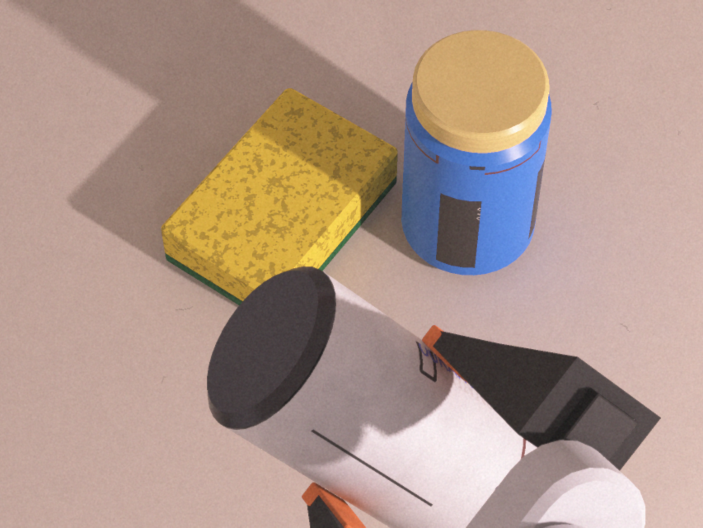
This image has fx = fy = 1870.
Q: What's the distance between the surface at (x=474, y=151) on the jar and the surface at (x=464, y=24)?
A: roughly 198 mm
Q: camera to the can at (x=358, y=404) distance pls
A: 657 mm or so.
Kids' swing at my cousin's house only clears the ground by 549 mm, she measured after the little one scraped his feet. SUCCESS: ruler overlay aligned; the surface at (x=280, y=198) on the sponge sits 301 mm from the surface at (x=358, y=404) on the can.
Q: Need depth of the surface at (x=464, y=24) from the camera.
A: 1040 mm from the camera.
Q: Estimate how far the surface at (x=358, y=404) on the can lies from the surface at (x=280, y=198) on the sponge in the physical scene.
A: According to the information above, 301 mm.
